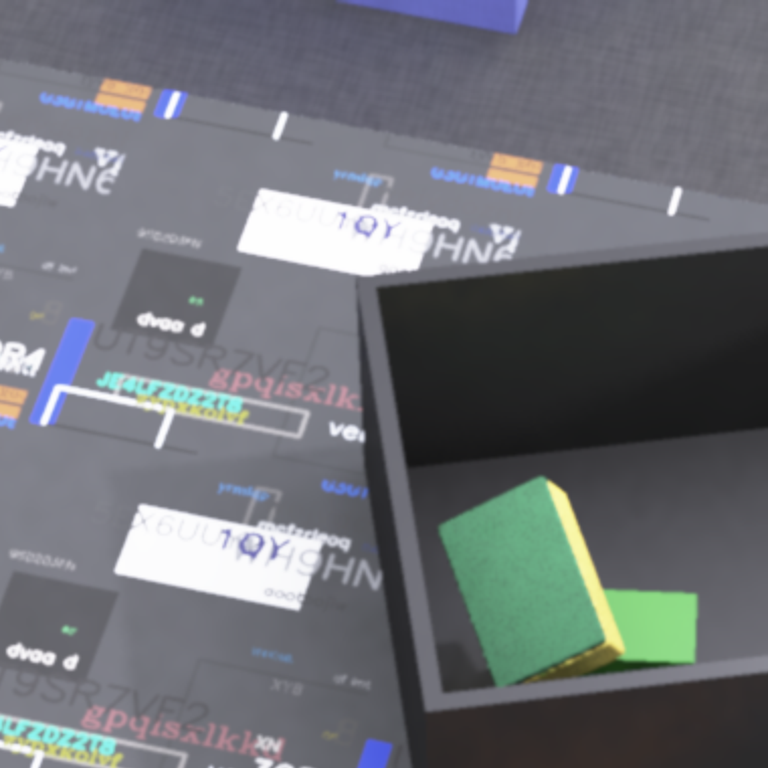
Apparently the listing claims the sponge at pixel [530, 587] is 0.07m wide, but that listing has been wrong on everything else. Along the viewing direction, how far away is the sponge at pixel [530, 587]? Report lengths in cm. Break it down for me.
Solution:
Real size: about 7.3 cm
Opposite edges: (467, 612), (591, 564)
Apparent size = sqrt((591 - 467)^2 + (612 - 564)^2) = 133 px
Focal length: about 4250 px
Depth = focal length * real size / apparent size = 4250 * 7.3 / 133 = 233.3 cm
